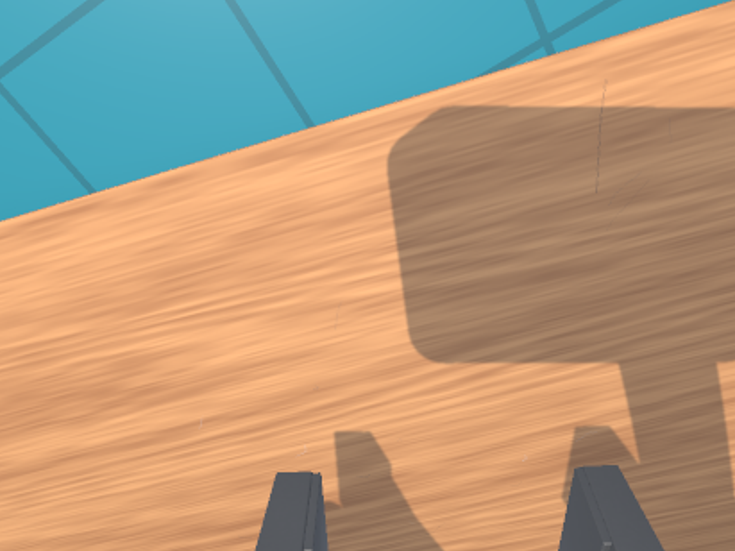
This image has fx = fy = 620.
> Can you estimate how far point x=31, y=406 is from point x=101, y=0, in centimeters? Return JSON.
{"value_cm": 9.1}
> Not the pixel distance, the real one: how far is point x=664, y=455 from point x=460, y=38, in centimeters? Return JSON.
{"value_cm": 11.3}
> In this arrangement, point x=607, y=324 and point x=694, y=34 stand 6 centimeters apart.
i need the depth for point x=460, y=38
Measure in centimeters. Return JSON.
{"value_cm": 11.2}
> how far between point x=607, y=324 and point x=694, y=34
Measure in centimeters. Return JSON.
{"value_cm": 6}
